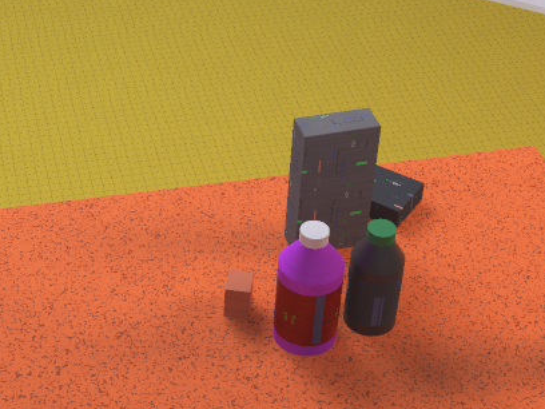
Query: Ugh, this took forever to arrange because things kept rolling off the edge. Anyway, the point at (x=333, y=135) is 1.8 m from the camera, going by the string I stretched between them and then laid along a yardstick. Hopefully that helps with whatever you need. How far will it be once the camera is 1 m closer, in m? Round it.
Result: 0.8 m
